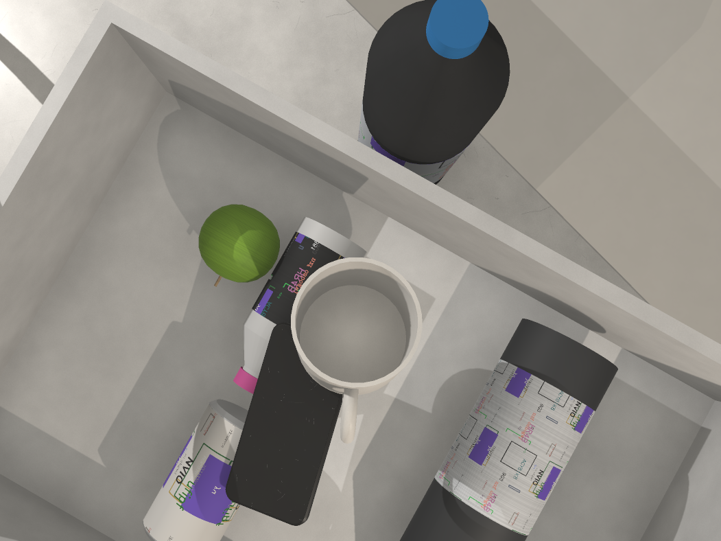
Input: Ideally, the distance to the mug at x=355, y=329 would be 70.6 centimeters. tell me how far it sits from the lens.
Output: about 58.4 centimeters
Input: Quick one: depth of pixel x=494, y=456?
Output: about 59.2 centimeters
